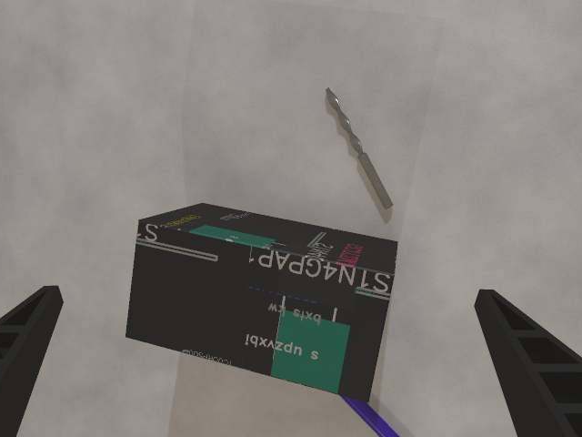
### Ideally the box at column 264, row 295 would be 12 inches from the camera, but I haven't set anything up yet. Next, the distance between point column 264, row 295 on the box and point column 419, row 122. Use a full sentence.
Point column 264, row 295 on the box and point column 419, row 122 are 5.6 inches apart.

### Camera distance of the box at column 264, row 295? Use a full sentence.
Relative to the camera, the box at column 264, row 295 sits at a depth of 9.9 inches.

